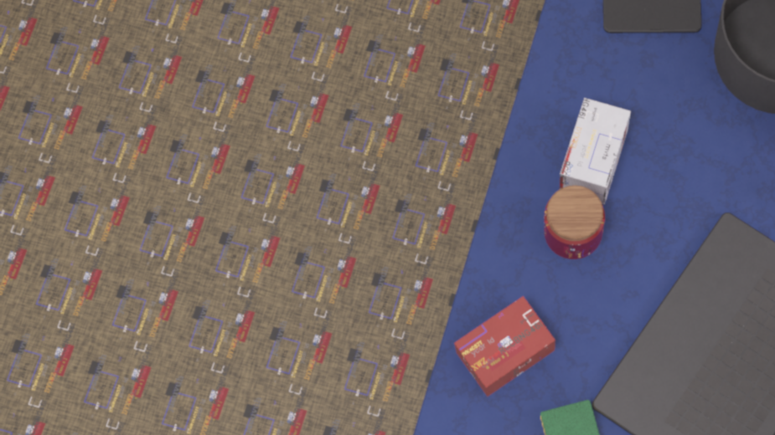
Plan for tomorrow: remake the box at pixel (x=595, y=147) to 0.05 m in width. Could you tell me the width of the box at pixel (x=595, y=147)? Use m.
0.07 m

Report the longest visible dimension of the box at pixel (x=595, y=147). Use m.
0.12 m

